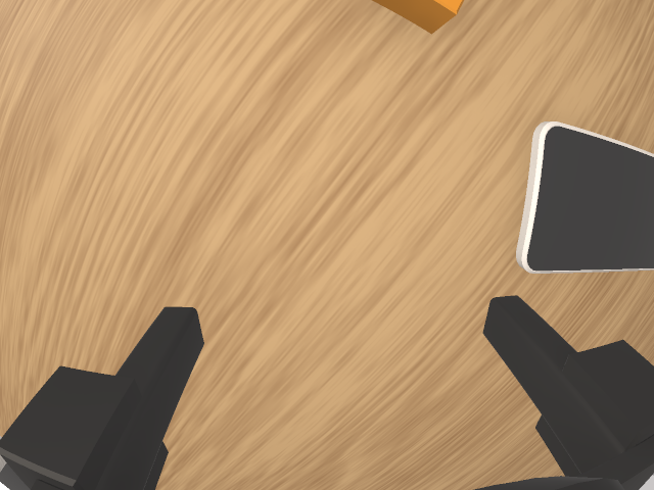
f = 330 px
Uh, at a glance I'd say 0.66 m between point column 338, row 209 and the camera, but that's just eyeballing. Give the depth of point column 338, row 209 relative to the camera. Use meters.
0.128 m
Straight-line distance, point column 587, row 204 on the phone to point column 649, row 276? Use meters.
0.106 m
